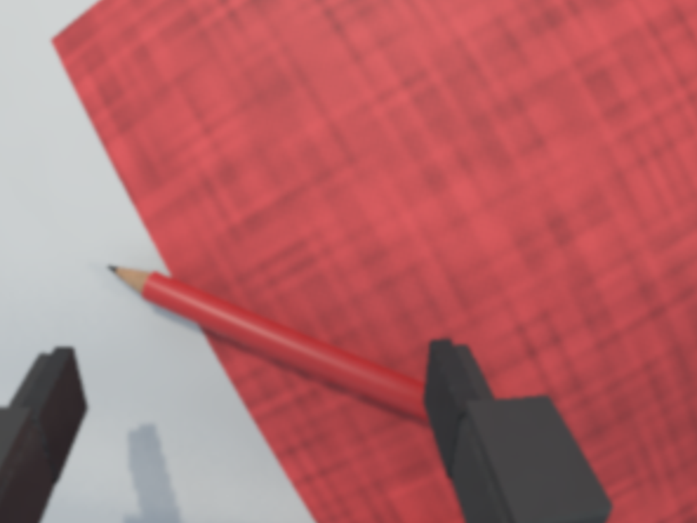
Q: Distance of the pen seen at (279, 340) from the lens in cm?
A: 18.1 cm
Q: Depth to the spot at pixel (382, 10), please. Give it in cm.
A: 17.6 cm
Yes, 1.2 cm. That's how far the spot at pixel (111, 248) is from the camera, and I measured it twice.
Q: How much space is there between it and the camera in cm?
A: That 1.2 cm doesn't fit this picture. I'd estimate 19.7 cm.
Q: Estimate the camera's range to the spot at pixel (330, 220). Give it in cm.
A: 18.5 cm
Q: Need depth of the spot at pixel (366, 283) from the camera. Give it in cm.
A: 18.6 cm
